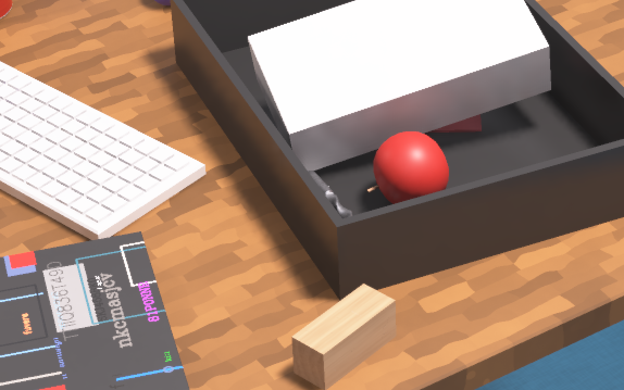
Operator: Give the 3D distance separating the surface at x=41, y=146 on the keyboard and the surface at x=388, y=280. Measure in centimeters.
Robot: 36 cm
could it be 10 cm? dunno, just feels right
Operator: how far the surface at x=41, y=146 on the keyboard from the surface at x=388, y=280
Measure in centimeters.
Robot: 36 cm
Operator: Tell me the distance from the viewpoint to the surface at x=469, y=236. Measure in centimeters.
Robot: 169 cm
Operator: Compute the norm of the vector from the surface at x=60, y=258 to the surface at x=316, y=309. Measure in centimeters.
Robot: 21 cm
